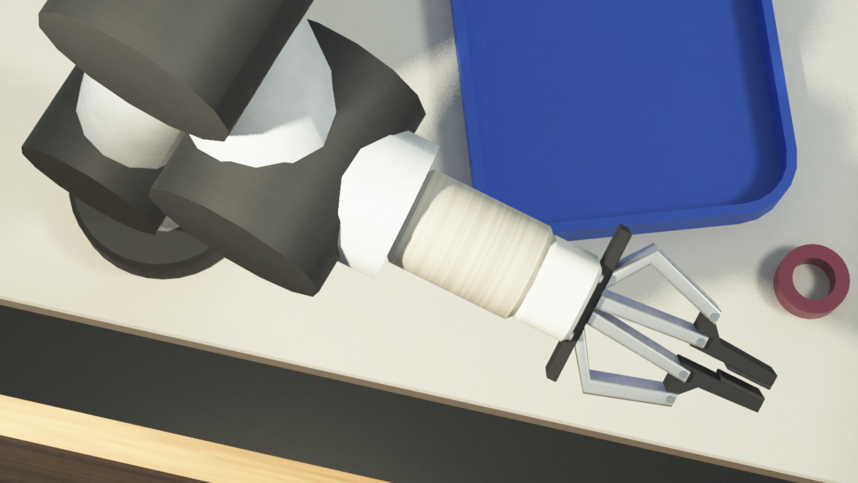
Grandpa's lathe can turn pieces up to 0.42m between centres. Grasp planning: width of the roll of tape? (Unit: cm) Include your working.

Depth ≈ 132.3 cm
Edges: (784, 308), (838, 254)
Apparent size = sqrt((838 - 784)^2 + (308 - 254)^2) = 76 px
Focal length ≈ 1790 px
Physical size = depth * apparent size / focal length = 132.3 * 76 / 1790 = 5.6 cm
